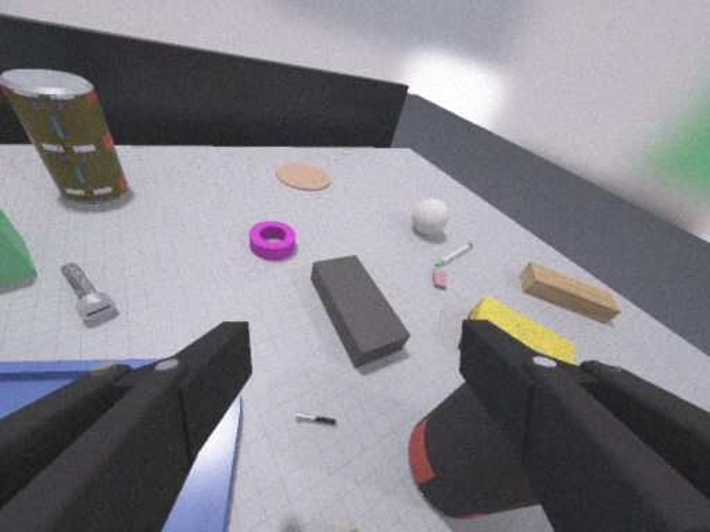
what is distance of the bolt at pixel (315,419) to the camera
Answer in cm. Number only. 21.1
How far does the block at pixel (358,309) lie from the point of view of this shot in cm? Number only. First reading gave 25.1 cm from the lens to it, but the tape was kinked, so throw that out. 26.8
